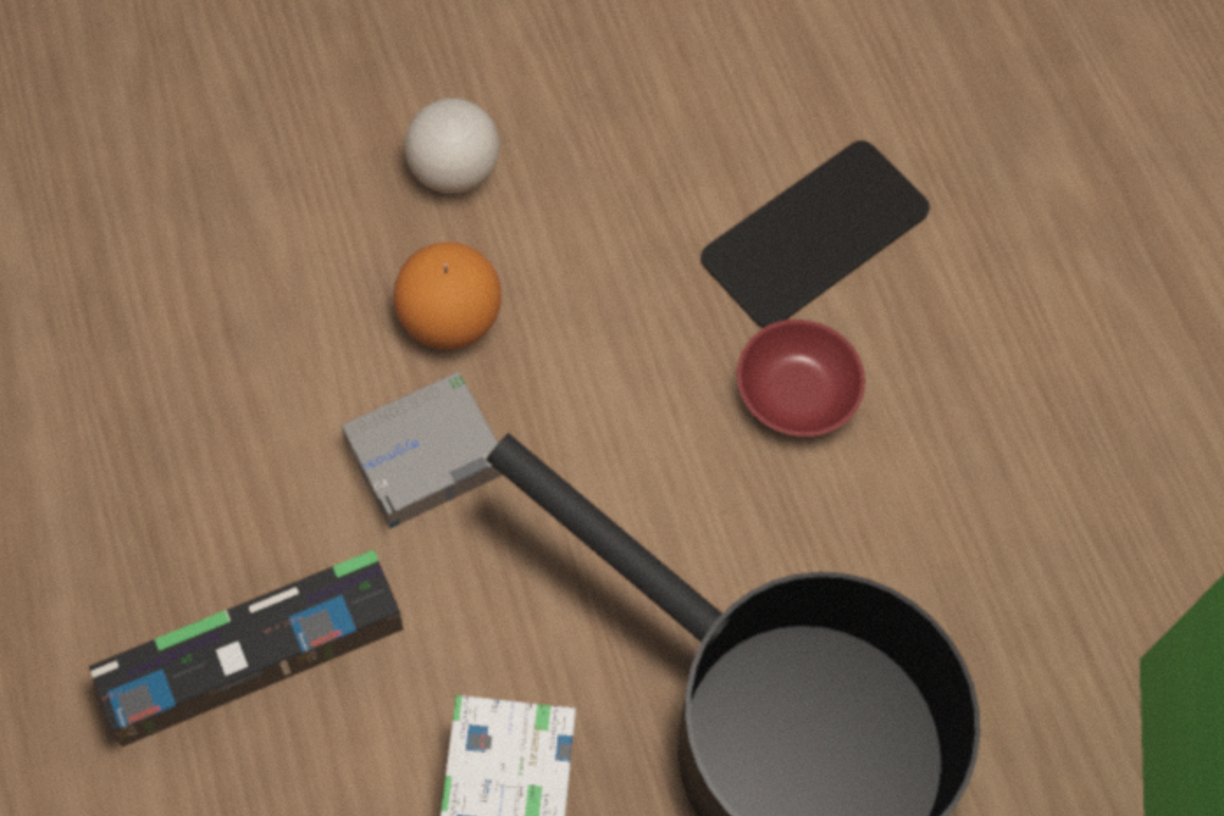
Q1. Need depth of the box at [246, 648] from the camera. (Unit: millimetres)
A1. around 1197 millimetres

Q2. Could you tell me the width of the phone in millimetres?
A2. around 74 millimetres

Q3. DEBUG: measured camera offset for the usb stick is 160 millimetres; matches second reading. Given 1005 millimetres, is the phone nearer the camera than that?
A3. nope

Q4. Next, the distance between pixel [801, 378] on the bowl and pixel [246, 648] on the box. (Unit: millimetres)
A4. around 411 millimetres

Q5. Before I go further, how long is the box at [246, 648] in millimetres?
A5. around 185 millimetres

